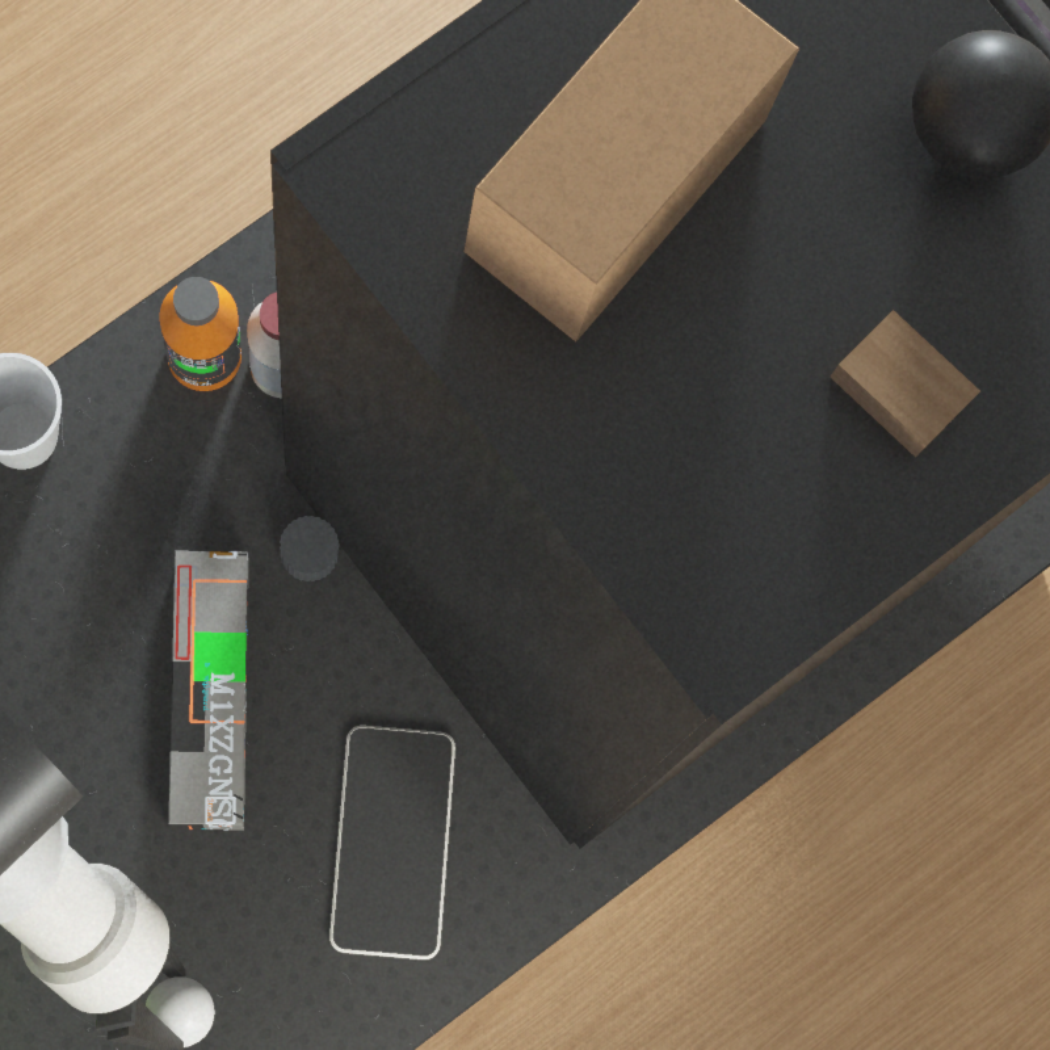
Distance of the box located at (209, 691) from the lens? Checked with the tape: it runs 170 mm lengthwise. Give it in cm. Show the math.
Actual size = 17.0 cm (given)
Opposite edges: (206, 828), (212, 551)
Size in the image = sqrt((212 - 206)^2 + (828 - 551)^2) = 277 px
Focal length ≈ 2640 px
Distance = focal length * actual size / size in the image = 2640 * 17.0 / 277 = 162.0 cm
